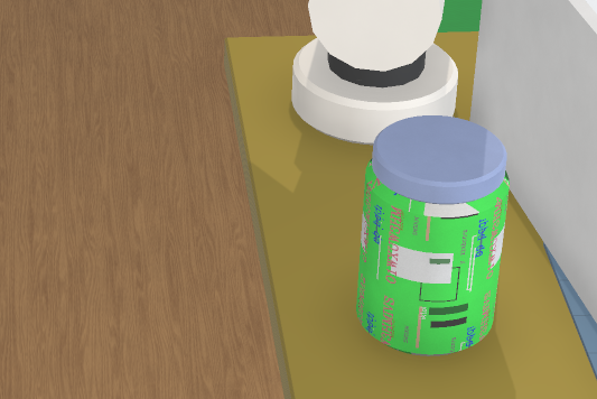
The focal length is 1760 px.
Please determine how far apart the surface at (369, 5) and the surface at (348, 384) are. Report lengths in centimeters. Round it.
29 cm
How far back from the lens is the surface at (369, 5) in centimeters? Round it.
119 cm
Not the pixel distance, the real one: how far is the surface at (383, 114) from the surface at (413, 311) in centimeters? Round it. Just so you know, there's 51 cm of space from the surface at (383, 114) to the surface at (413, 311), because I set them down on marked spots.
51 cm
